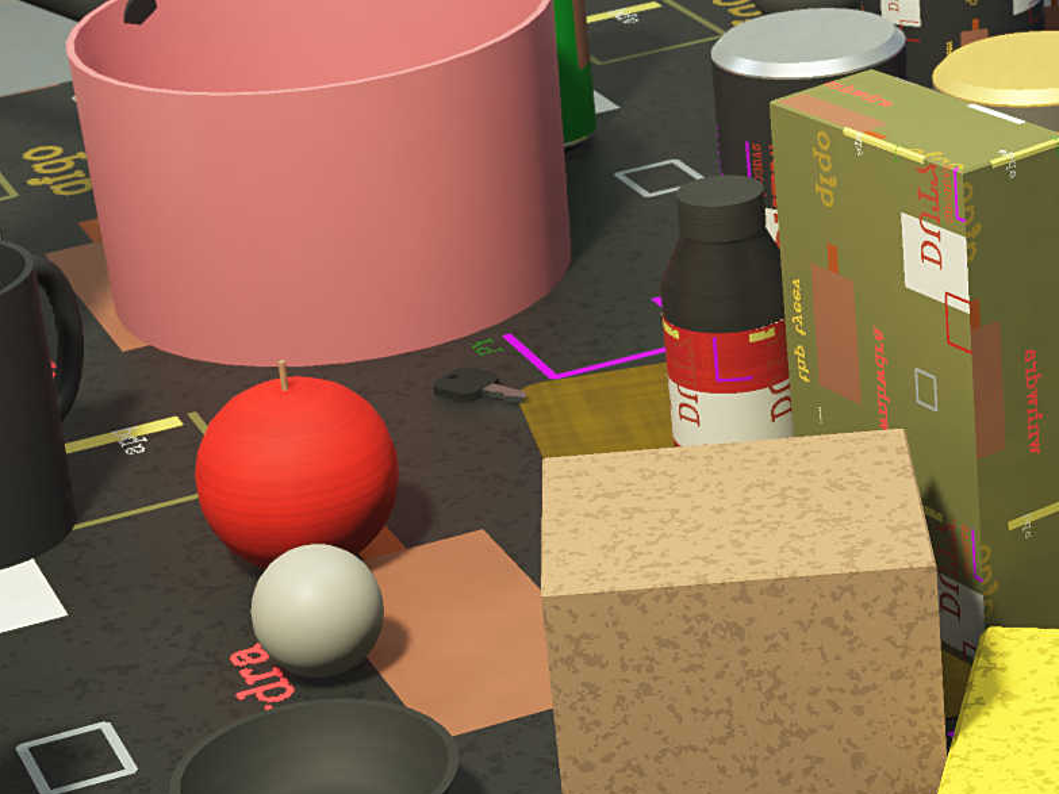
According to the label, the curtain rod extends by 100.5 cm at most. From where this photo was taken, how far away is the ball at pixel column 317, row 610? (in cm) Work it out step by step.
Real size ~ 4.2 cm
Edges: (252, 610), (383, 610)
Apparent size = 383 - 252 = 131 px
Focal length ~ 3300 px
Depth = focal length * real size / apparent size = 3300 * 4.2 / 131 = 105.8 cm
